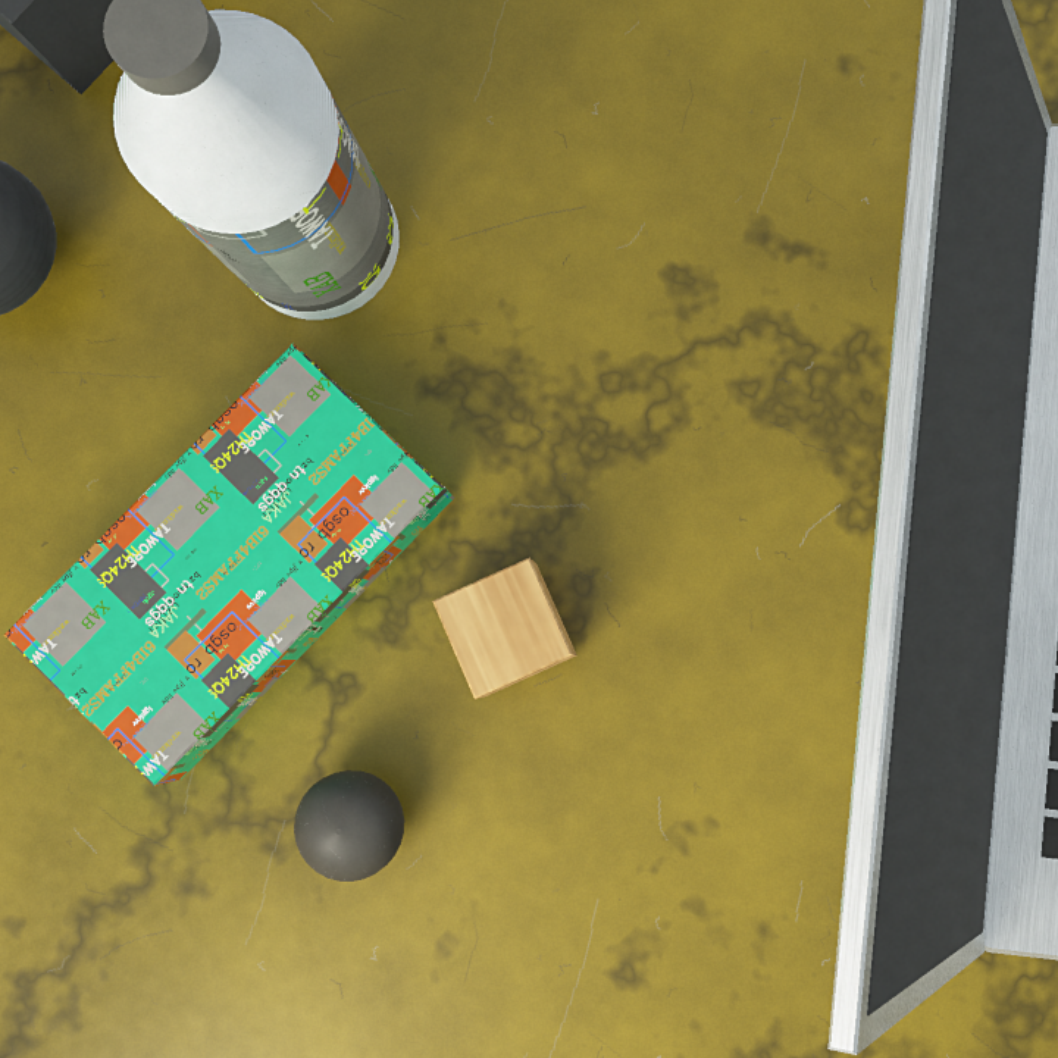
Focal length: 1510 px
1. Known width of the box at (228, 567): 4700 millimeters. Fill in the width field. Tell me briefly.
That 4700 millimeters doesn't fit this picture. I'd estimate 89 millimeters.
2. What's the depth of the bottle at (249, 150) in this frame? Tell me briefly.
Its depth is about 473 millimeters.
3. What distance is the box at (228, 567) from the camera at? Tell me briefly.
Roughly 591 millimeters.
